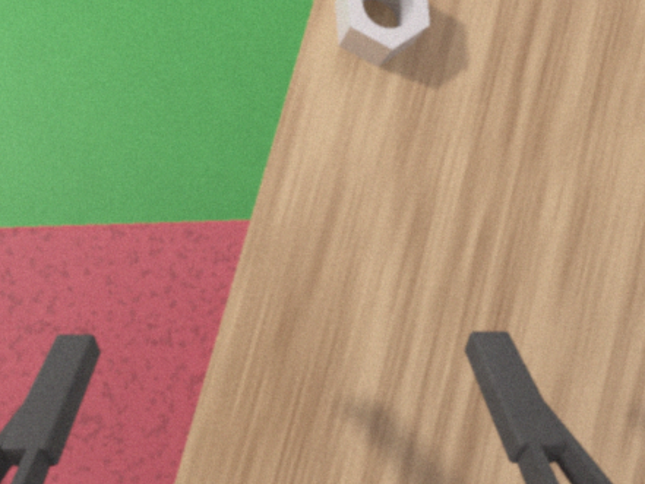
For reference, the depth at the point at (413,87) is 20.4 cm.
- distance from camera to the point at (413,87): 20.4 cm
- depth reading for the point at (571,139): 22 cm
